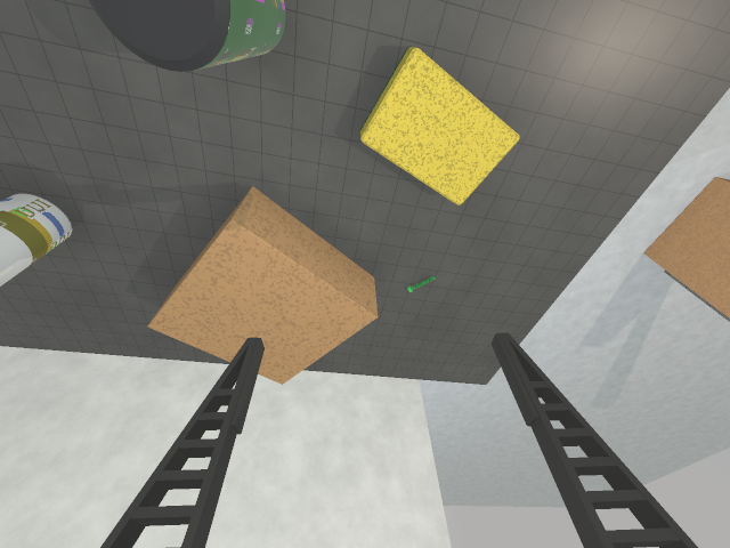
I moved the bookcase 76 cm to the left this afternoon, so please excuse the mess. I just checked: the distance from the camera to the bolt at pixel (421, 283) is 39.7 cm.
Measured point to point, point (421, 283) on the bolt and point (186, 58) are 32.6 cm apart.
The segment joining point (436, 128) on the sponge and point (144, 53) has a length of 20.2 cm.
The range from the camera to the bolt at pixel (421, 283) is 39.7 cm.
